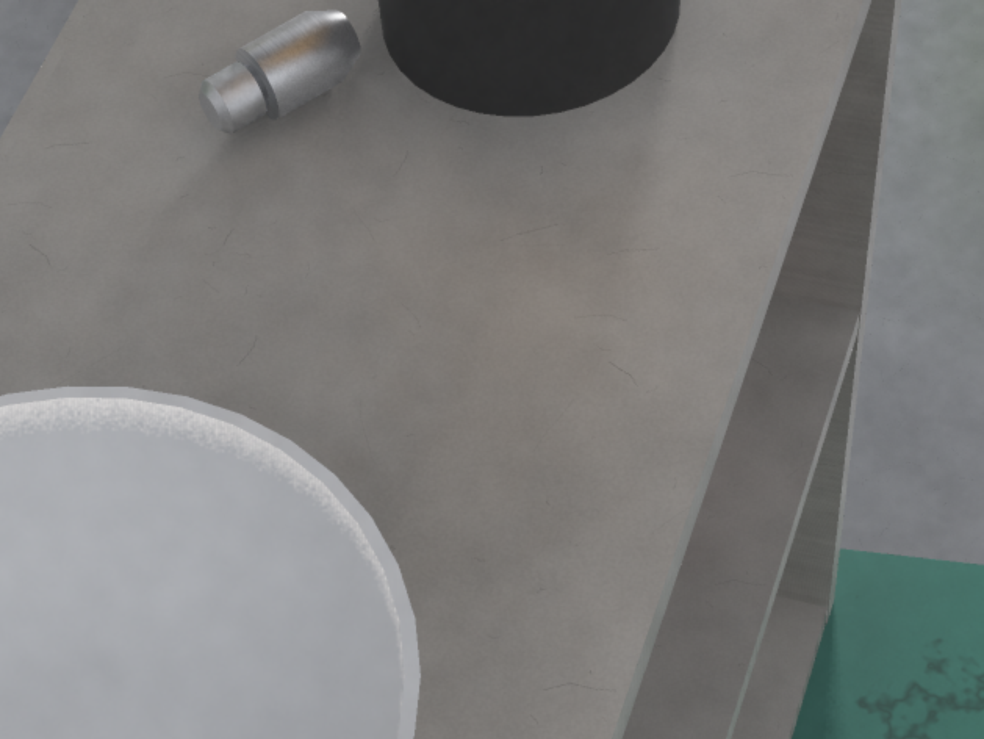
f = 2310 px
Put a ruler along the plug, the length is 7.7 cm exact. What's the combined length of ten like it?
77 cm.
